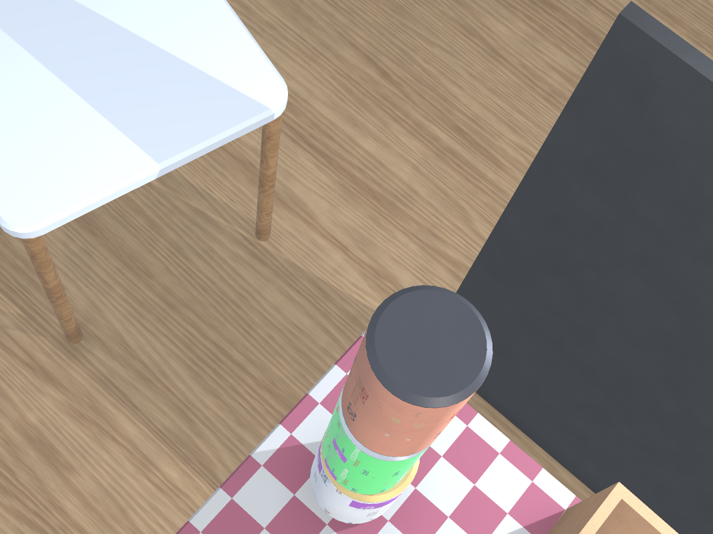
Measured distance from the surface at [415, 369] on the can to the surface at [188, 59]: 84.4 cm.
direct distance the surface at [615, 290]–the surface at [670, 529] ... 44 cm
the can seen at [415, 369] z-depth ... 41 cm
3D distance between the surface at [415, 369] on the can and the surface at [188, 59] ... 84.4 cm
